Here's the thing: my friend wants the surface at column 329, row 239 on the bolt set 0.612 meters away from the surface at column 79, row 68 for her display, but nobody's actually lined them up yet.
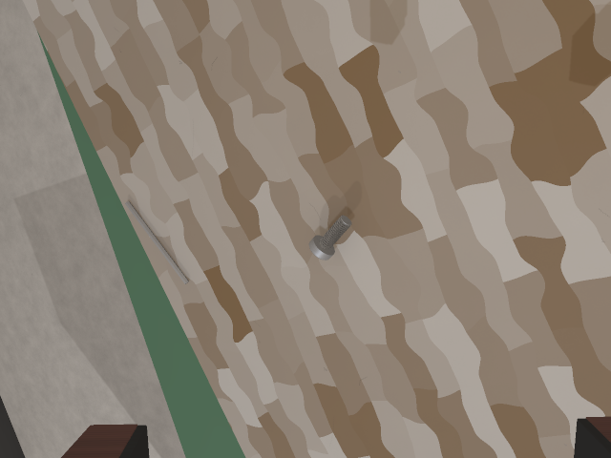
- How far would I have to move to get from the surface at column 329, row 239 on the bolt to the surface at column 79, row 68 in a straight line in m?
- 0.217 meters
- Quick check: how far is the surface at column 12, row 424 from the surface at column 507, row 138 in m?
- 2.402 meters
